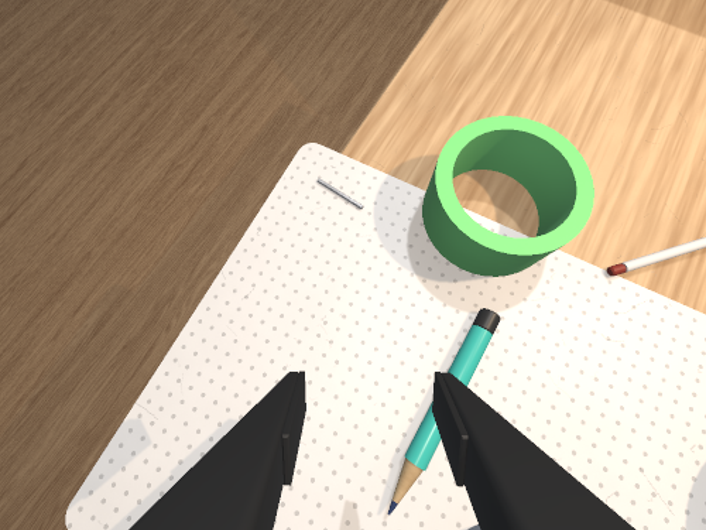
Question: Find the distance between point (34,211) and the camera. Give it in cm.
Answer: 129.6 centimetres.

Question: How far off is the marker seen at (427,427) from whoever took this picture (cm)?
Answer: 21.3 centimetres.

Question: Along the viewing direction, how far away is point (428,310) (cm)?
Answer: 24.6 centimetres.

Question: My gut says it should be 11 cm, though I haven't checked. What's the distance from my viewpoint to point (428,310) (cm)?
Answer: 24.6 centimetres.

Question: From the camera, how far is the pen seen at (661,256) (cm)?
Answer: 24.8 centimetres.

